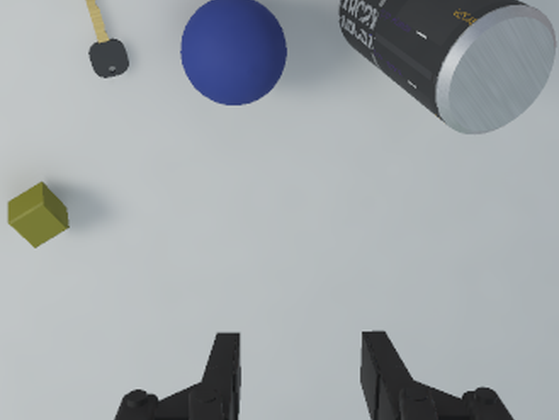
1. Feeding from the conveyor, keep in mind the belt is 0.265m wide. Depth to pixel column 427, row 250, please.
Around 0.539m.
